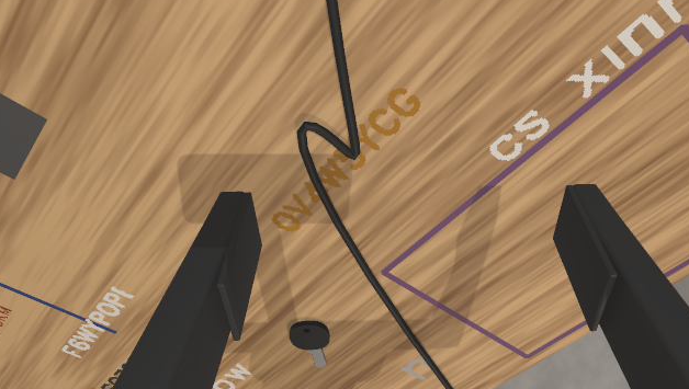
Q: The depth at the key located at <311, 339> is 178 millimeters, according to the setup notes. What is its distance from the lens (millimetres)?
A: 178 millimeters.
